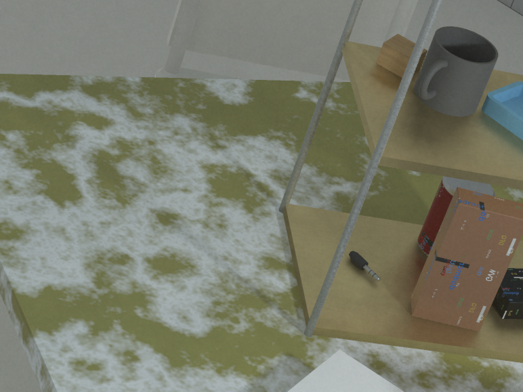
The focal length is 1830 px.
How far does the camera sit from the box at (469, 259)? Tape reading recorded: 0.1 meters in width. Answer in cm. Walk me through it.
True size ≈ 10.0 cm (from the question)
Endpoints: (433, 245), (504, 275)
Apparent size = √((504 - 433)² + (275 - 245)²) = 77 px
Distance from the camera = focal length × true size / apparent size = 1830 × 10.0 / 77 = 237.7 cm
